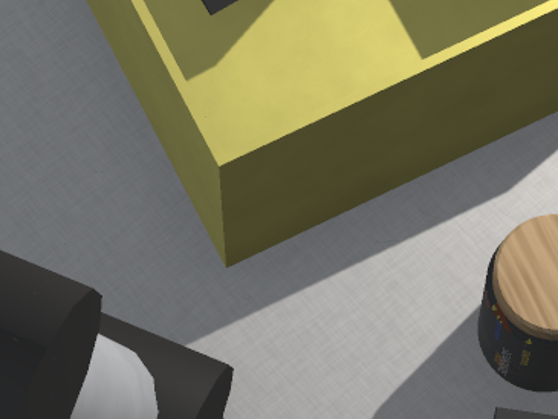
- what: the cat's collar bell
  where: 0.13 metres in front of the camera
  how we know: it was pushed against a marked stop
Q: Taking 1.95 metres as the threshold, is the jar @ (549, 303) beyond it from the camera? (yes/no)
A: No.
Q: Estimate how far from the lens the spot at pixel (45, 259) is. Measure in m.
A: 1.74 metres.
